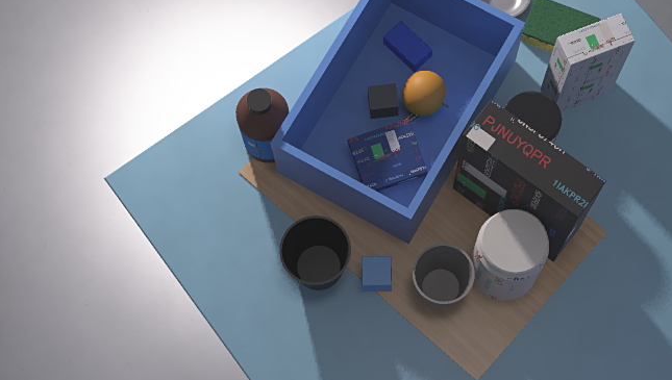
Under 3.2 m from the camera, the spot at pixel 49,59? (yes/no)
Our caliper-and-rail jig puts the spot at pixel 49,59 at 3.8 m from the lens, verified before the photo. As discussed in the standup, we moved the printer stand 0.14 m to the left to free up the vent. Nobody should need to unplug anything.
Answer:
no
